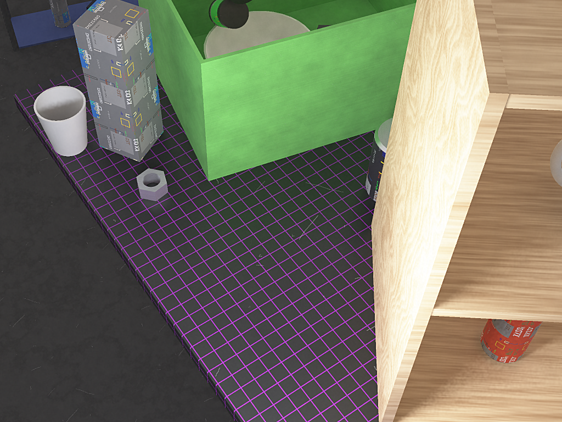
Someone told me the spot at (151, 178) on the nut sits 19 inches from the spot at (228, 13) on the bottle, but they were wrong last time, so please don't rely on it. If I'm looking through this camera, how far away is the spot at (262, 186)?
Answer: 43.9 inches.
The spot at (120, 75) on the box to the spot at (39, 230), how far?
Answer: 47.6 inches.
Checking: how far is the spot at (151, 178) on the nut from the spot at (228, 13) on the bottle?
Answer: 10.1 inches.
